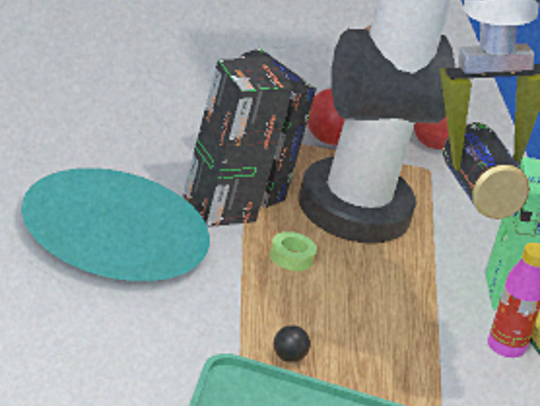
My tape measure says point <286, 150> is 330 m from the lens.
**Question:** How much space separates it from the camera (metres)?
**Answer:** That 330 m doesn't fit this picture. I'd estimate 4.69 m.

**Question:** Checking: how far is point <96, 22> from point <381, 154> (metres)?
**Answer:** About 0.51 m.

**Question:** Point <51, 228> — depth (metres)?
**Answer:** About 4.57 m.

